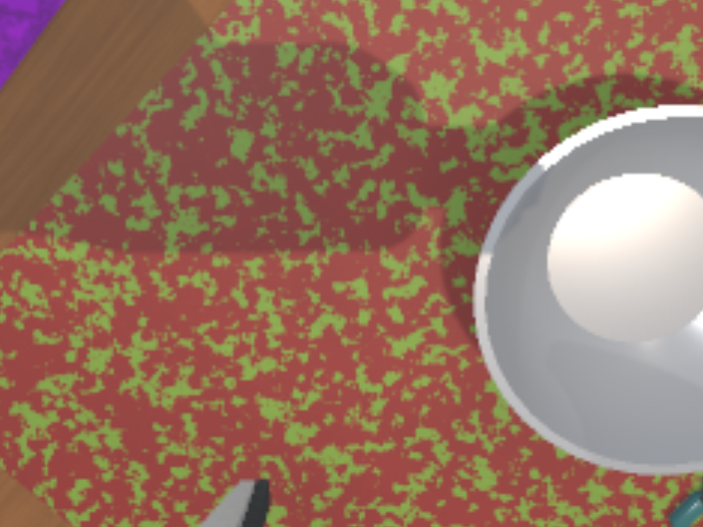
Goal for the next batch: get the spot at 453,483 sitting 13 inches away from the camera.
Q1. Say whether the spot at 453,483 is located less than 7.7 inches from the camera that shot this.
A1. No

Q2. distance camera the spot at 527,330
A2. 8.5 inches

